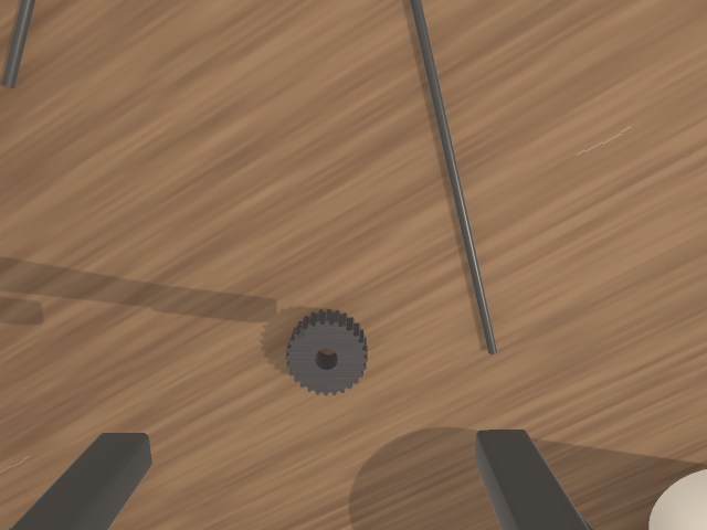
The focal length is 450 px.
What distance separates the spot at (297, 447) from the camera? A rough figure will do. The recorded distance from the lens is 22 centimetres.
The camera is 22 centimetres from the spot at (297, 447).

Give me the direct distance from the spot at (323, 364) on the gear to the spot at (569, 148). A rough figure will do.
Straight line: 14 centimetres.

